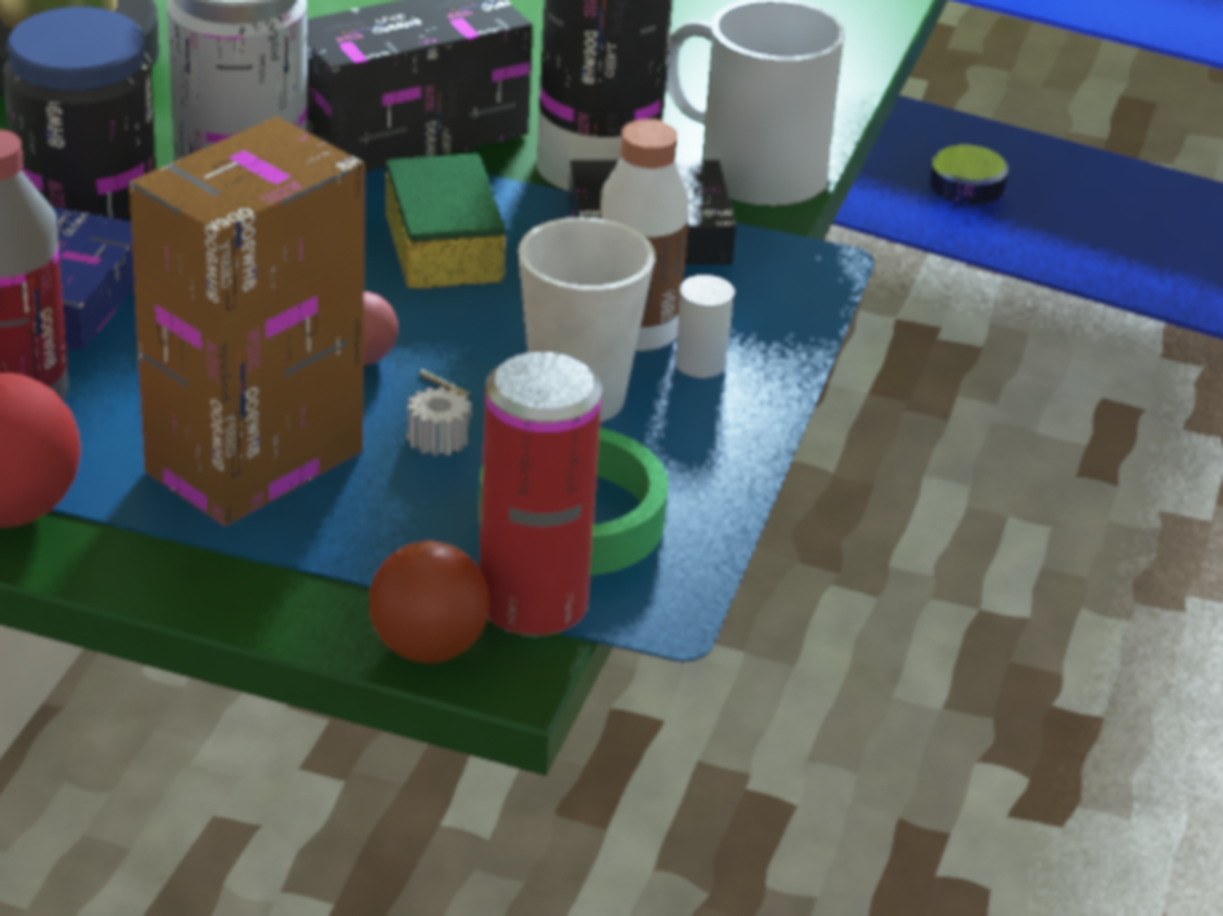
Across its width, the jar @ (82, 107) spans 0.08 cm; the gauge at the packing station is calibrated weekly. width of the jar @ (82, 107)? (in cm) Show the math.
0.08 cm can't be right, so I'll go by the picture.
Depth ~ 157.7 cm
Edges: (6, 118), (152, 111)
Span in pixels = sqrt((152 - 6)**2 + (118 - 111)**2) = 146 px
Focal length ~ 2750 px
Real span = depth * span in pixels / focal length = 157.7 * 146 / 2750 = 8.4 cm
